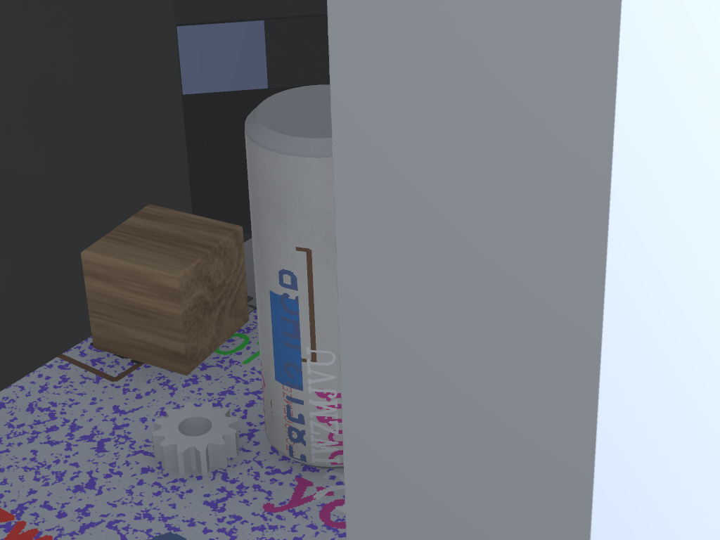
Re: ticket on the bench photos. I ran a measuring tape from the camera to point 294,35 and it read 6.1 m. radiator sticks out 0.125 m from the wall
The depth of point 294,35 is 6.1 m.
